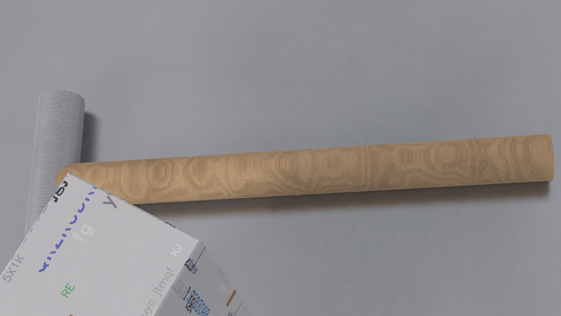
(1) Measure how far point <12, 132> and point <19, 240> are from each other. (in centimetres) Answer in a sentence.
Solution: A straight line from point <12, 132> to point <19, 240> would be 7 centimeters long.
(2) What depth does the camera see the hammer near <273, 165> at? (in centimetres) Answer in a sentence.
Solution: The camera sees the hammer near <273, 165> at a depth of 55.7 centimeters.
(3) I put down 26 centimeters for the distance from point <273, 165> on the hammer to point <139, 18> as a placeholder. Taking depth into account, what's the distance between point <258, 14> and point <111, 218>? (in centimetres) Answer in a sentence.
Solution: The straight-line distance between point <258, 14> and point <111, 218> is 24.5 centimeters.
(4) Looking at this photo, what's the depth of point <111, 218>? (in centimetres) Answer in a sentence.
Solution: Relative to the camera, point <111, 218> sits at a depth of 41.6 centimeters.
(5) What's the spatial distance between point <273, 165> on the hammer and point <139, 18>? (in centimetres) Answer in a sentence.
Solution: The vector from point <273, 165> on the hammer to point <139, 18> has a length of 14.8 centimeters.
